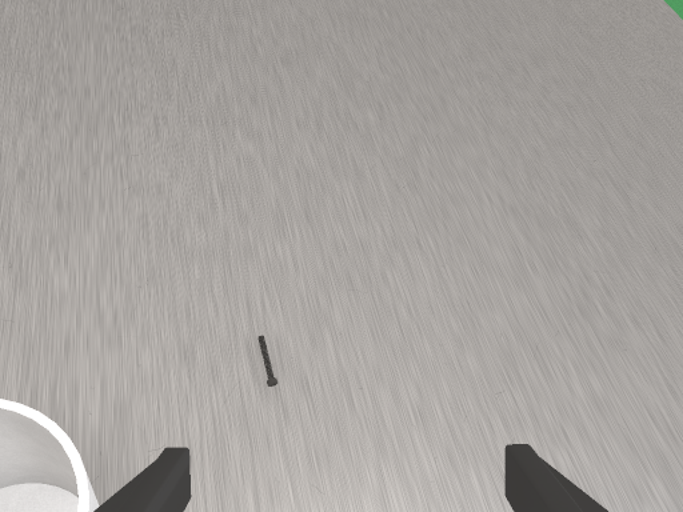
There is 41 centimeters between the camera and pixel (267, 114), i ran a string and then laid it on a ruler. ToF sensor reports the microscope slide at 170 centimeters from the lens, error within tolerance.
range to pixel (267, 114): 41 centimeters
